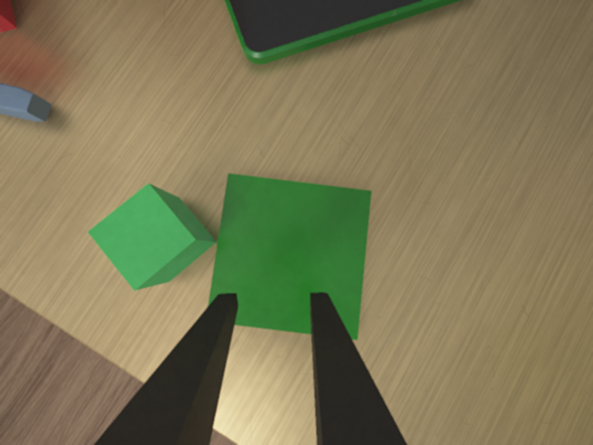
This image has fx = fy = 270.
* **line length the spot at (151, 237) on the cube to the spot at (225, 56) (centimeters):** 10.5
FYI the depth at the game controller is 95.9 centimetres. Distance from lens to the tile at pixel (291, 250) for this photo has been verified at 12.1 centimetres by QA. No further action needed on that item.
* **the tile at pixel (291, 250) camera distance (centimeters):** 12.1
